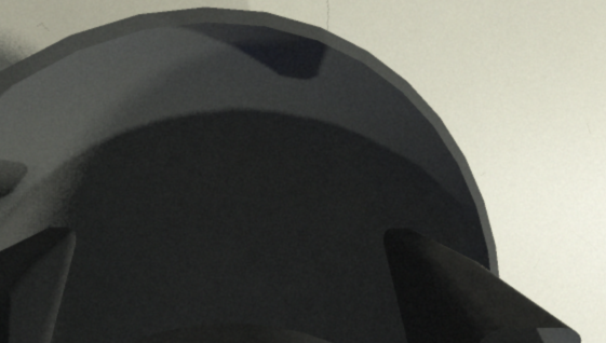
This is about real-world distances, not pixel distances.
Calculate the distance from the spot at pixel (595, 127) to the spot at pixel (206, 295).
Around 0.209 m, point to point.

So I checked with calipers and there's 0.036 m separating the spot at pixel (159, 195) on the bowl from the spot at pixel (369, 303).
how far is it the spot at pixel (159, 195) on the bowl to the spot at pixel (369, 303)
Based on your figure, 0.036 m.

